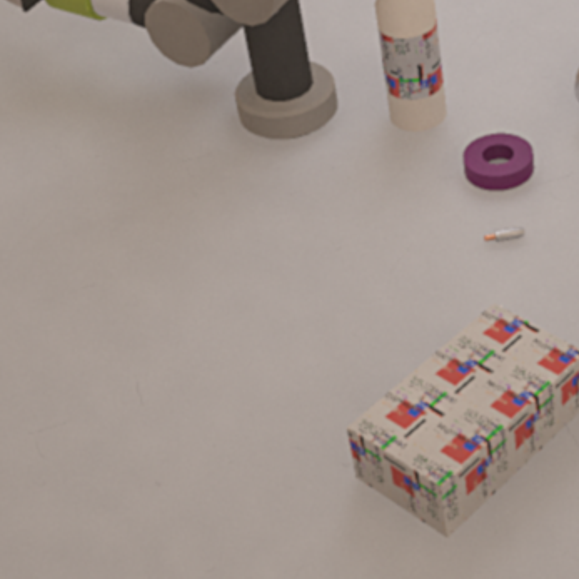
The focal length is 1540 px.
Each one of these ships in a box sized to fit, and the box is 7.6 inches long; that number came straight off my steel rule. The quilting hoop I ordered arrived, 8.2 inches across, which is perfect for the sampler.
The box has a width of 4.6 inches.
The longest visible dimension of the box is 7.6 inches.
